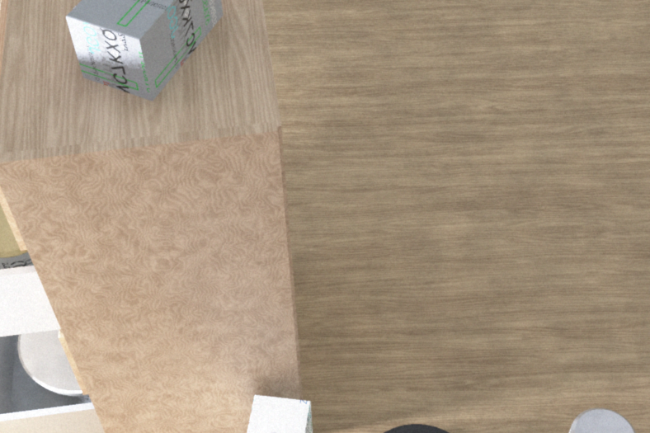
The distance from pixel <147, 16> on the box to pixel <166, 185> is 14 cm.
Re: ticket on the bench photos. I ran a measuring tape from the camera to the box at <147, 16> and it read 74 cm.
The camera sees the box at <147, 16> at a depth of 74 cm.
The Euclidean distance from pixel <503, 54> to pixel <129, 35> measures 94 cm.
